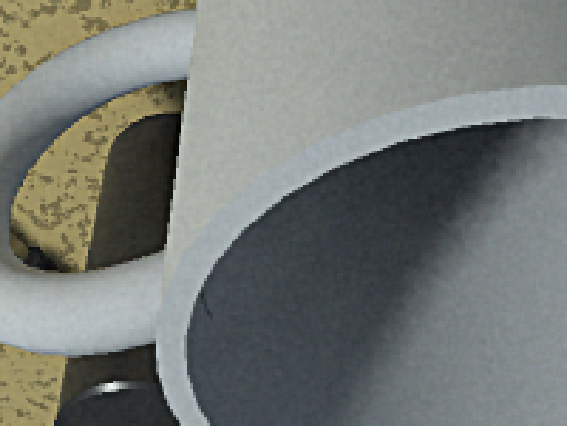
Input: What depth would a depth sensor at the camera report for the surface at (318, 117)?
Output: 87 millimetres
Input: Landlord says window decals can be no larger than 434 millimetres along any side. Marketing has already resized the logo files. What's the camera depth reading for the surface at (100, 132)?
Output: 198 millimetres
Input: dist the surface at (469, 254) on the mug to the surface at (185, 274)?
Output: 71 millimetres
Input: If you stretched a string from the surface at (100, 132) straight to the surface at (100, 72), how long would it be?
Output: 43 millimetres
